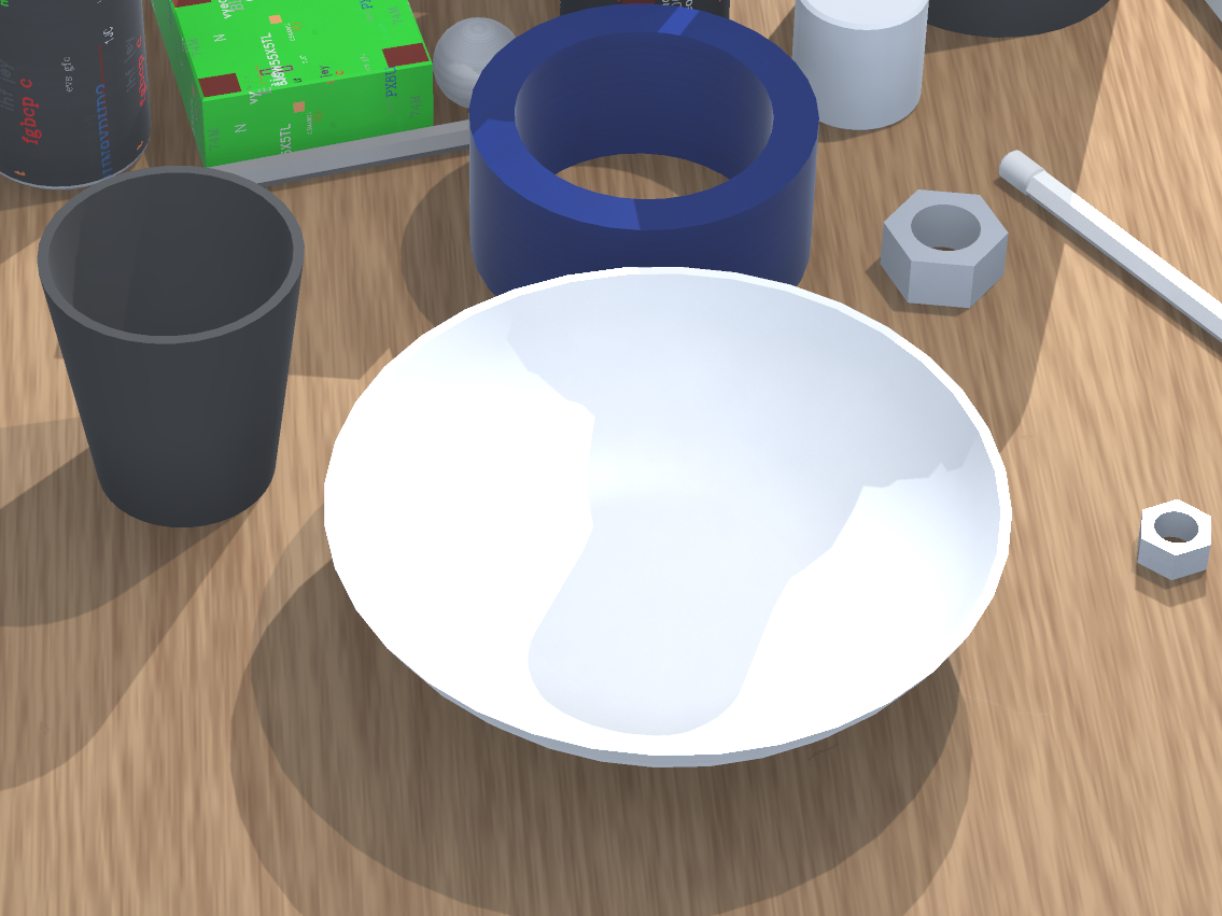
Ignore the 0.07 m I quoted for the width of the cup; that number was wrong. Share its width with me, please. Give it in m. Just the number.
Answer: 0.06
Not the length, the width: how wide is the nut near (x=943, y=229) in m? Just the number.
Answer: 0.04
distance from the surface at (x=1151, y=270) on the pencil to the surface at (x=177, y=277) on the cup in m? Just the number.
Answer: 0.29
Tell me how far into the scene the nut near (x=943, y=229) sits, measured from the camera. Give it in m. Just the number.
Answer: 1.3
